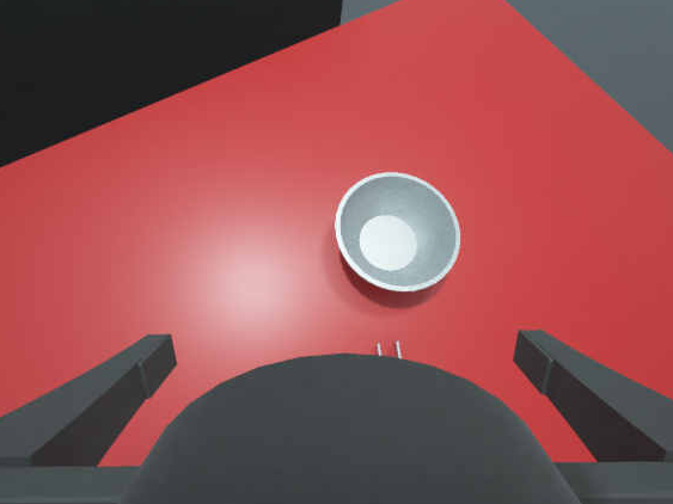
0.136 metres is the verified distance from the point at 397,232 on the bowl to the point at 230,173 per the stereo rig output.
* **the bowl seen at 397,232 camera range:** 0.233 metres
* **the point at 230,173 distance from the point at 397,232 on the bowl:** 0.136 metres
